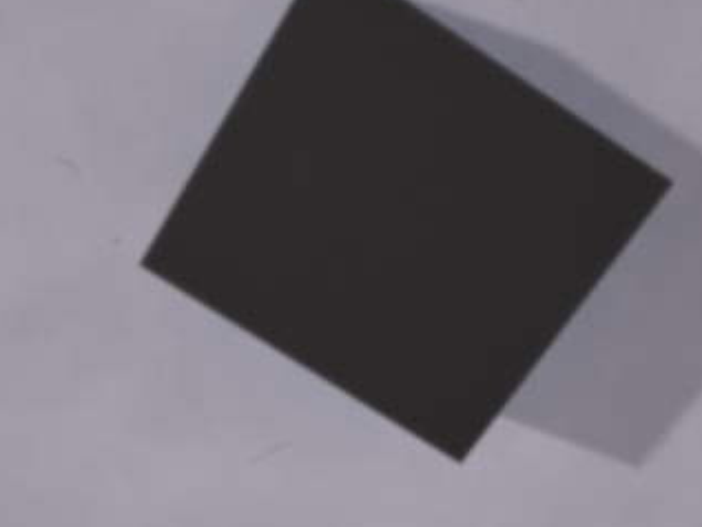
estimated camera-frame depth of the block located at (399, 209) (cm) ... 11
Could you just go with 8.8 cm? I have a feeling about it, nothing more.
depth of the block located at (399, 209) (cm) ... 11
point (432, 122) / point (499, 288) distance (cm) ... 2.3
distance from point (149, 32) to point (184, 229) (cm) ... 3.8
